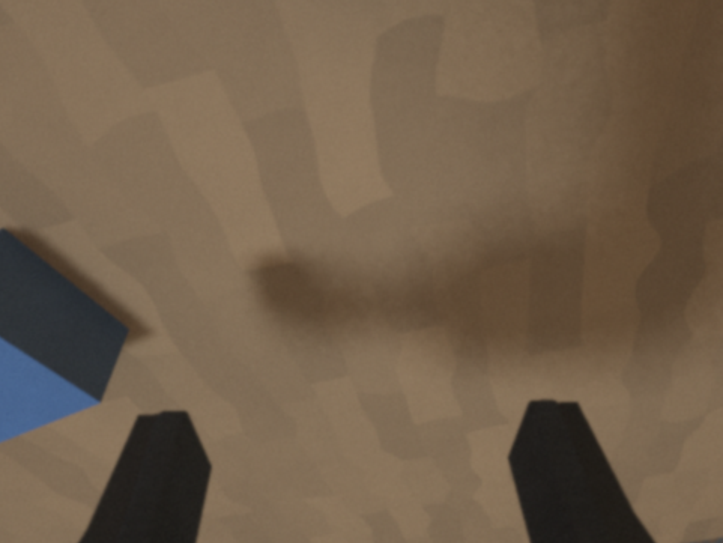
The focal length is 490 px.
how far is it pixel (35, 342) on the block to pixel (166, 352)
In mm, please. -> They're about 48mm apart.
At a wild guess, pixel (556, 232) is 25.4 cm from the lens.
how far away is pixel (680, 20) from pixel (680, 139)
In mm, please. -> About 33mm.
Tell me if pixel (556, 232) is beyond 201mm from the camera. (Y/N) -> N
